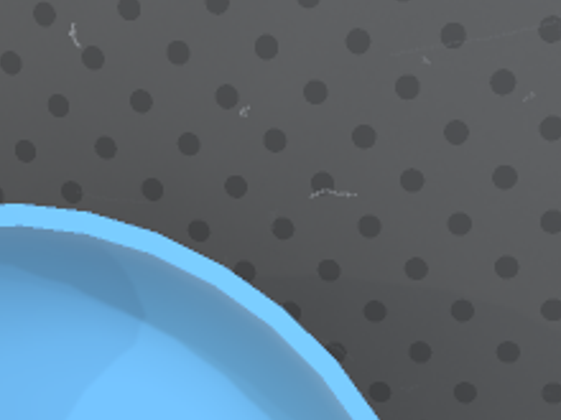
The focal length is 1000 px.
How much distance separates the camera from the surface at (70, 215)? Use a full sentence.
The surface at (70, 215) is at a depth of 134 millimeters.

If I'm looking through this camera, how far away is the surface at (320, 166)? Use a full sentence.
Seen from the camera, the surface at (320, 166) lies at a depth of 150 millimeters.

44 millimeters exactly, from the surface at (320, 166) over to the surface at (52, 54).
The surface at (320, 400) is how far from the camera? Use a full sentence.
The surface at (320, 400) is at a depth of 143 millimeters.

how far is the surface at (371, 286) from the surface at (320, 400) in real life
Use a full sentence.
A straight line from the surface at (320, 400) to the surface at (371, 286) would be 20 millimeters long.

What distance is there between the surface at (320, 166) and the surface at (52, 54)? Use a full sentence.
Going straight from the surface at (320, 166) to the surface at (52, 54) covers 44 millimeters.

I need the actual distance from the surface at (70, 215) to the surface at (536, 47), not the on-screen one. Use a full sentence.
Measured point to point, the surface at (70, 215) and the surface at (536, 47) are 67 millimeters apart.

